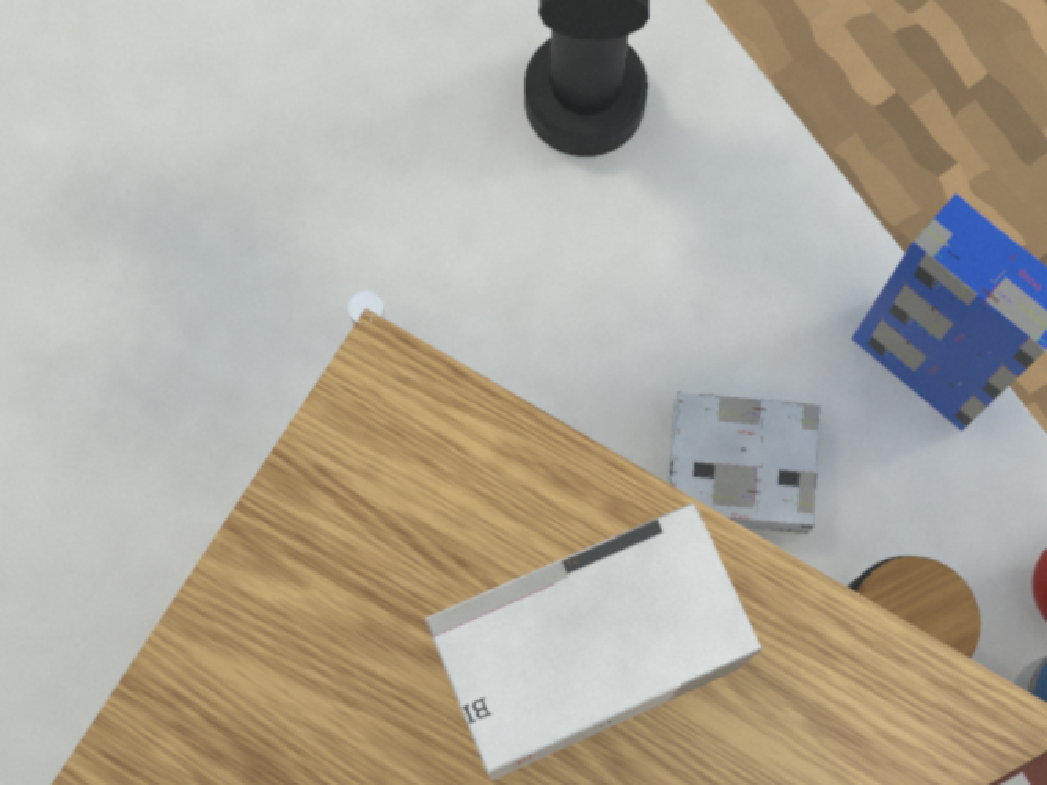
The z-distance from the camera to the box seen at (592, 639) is 64.4 cm.
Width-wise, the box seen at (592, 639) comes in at 6.2 cm.
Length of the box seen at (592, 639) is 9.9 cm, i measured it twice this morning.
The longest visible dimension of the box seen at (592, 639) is 9.9 cm.
